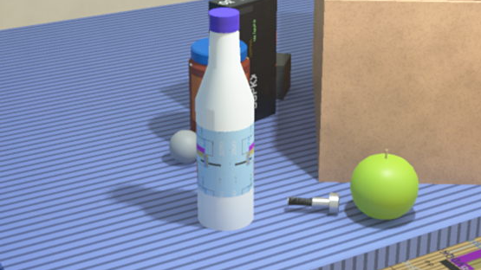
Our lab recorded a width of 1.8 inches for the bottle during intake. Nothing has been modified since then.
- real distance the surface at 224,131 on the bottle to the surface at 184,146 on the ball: 5.5 inches
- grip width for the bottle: 1.8 inches
